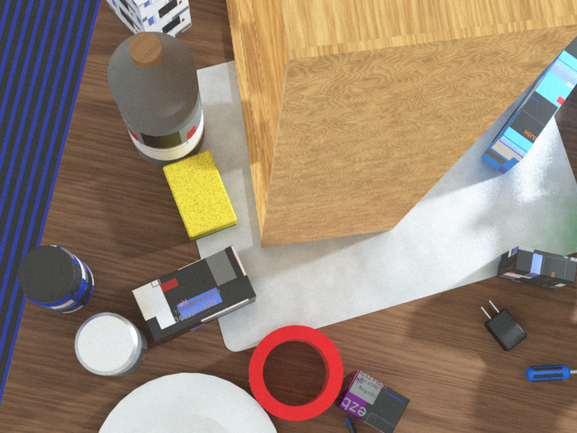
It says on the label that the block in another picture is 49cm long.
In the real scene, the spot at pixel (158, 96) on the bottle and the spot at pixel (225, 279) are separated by 24.8cm, point to point.
